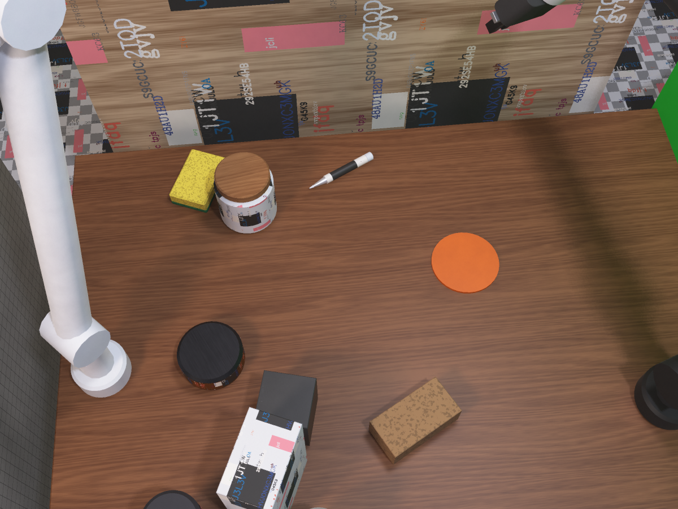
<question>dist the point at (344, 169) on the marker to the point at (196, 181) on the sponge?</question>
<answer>8.6 inches</answer>
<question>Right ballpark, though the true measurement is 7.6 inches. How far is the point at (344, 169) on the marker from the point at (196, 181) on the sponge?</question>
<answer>7.6 inches</answer>
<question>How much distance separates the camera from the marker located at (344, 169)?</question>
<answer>40 inches</answer>
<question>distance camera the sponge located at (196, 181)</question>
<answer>39.1 inches</answer>
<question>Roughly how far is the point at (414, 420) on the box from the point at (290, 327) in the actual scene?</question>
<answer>7.4 inches</answer>
